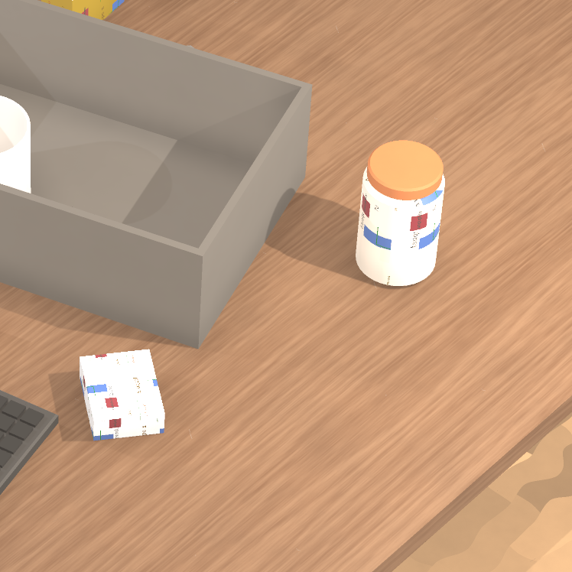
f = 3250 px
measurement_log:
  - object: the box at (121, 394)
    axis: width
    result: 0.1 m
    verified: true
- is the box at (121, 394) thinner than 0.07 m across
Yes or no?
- no
